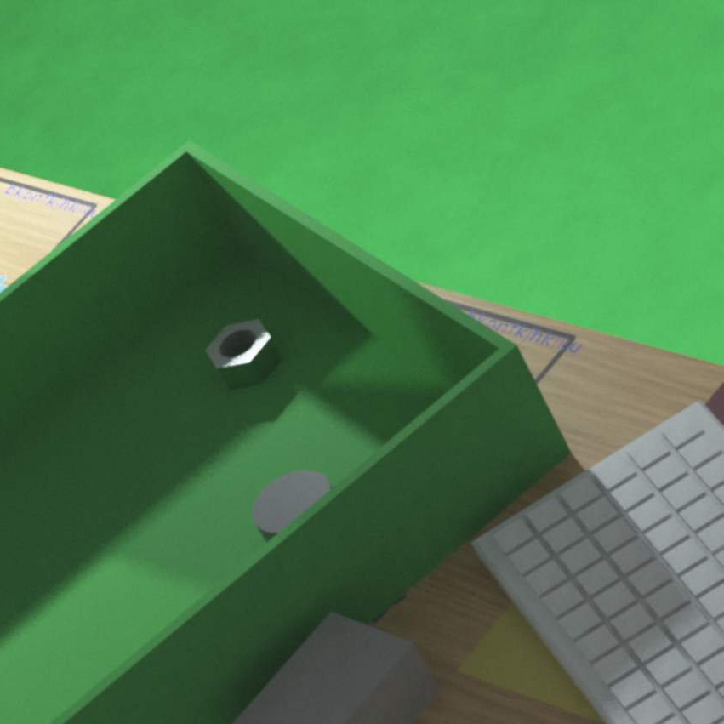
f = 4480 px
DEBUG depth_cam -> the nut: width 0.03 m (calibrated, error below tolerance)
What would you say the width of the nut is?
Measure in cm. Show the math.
Real size ~ 3.0 cm (given)
No estimate is needed, so the answer is 3.0 cm.
